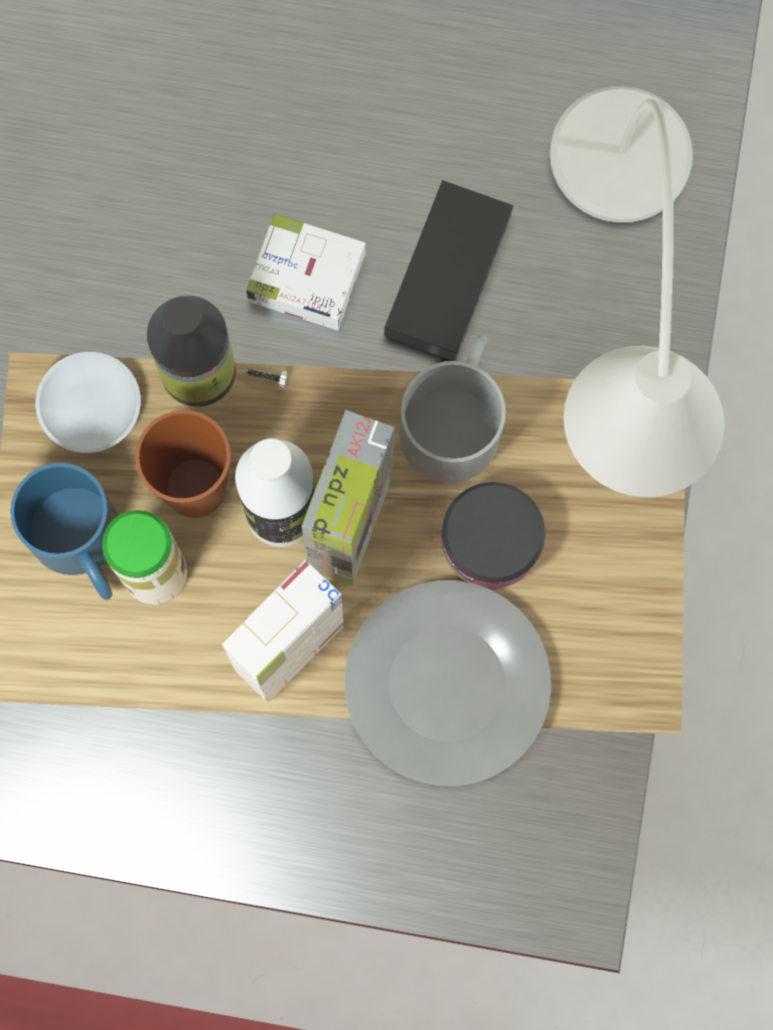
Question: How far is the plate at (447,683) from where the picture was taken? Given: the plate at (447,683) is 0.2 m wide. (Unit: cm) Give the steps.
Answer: True size = 20.0 cm (your figure)
Edges: (344, 683), (550, 683)
Size in pixels = 550 − 344 = 206 px
Focal length ≈ 1850 px
Distance = focal length × true size / size in pixels = 1850 × 20.0 / 206 = 179.6 cm
